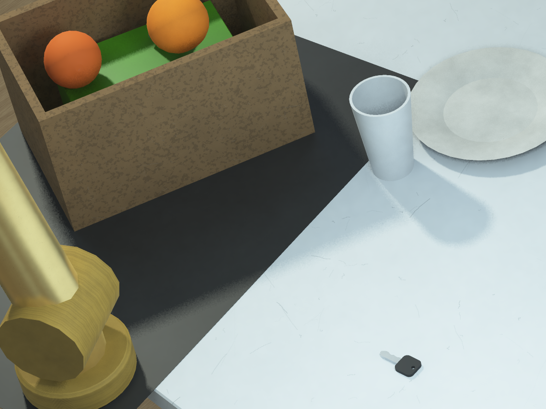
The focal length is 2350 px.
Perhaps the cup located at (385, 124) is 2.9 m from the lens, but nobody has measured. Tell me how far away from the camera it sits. It's about 2.55 m away.
